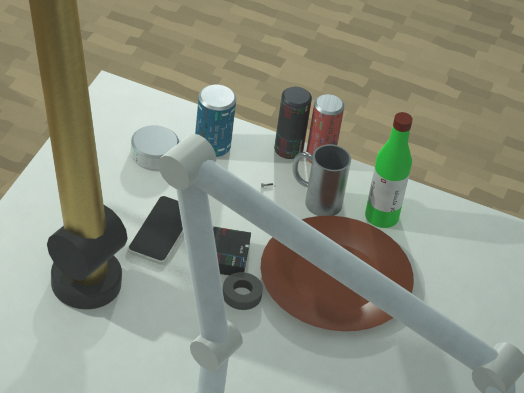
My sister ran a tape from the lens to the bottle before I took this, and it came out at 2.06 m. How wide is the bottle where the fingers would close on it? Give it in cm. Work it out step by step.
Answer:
Distance ≈ 206.0 cm, as given
Endpoints: (374, 165), (409, 173)
Size in the image = √((409 - 374)² + (173 - 165)²) = 36 px
Focal length ≈ 1540 px
Physical size = distance · size in the image / focal length = 206.0 · 36 / 1540 = 4.8 cm
